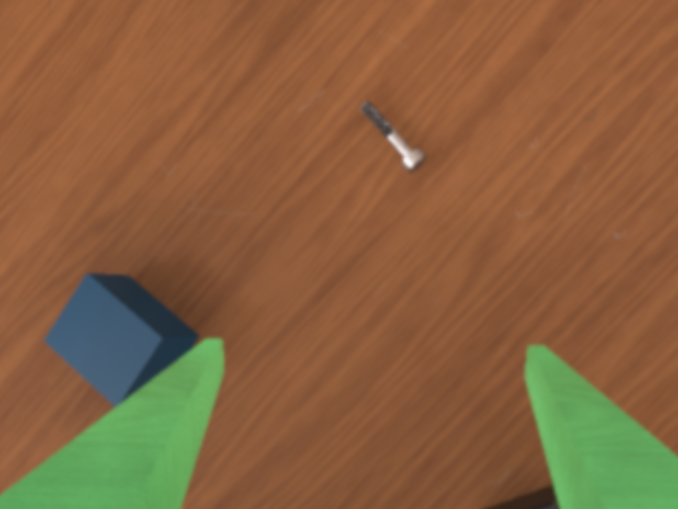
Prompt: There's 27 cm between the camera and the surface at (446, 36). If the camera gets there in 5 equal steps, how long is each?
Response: 5.4 cm

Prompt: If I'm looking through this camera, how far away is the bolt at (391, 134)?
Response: about 26.8 cm

